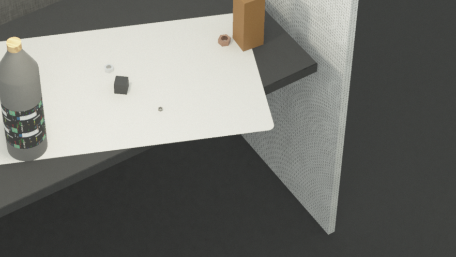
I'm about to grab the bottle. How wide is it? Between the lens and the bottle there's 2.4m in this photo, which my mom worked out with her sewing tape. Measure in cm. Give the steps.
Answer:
Depth: about 240.0 cm (from the question)
Edge pixels: (0, 102), (42, 96)
Apparent size = sqrt((42 - 0)^2 + (102 - 96)^2) = 42 px
Focal length: about 1380 px
True size = depth * apparent size / focal length = 240.0 * 42 / 1380 = 7.3 cm
